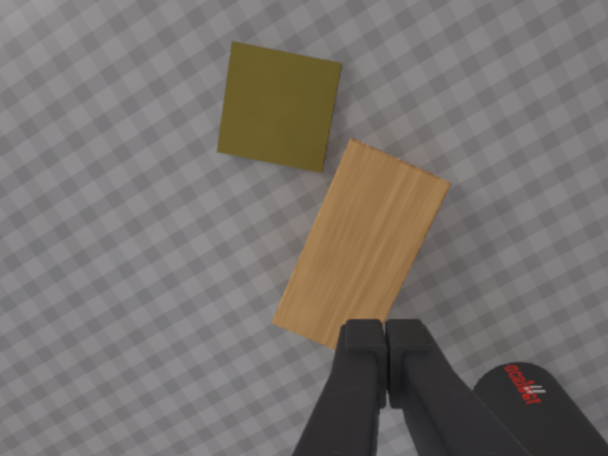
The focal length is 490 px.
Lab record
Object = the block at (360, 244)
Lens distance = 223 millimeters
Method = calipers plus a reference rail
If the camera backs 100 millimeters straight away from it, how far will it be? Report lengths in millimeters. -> 323 millimeters
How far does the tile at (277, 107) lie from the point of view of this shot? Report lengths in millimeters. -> 250 millimeters
